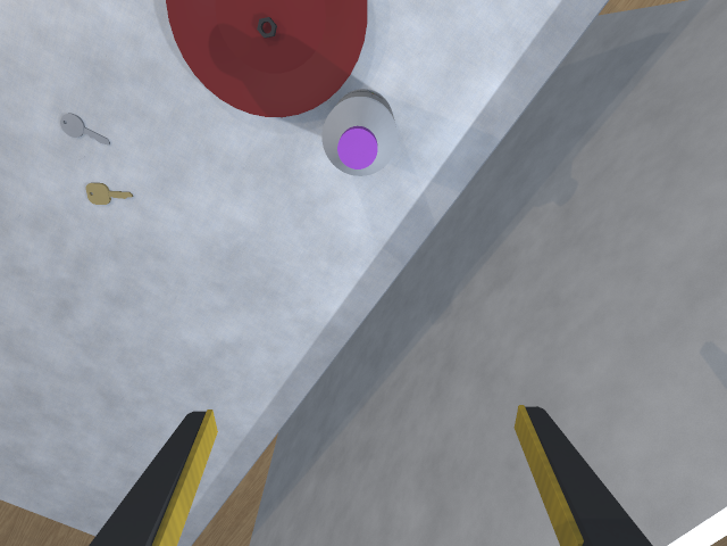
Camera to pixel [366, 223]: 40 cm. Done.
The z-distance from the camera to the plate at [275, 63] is 34.3 cm.
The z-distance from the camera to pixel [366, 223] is 40 cm.
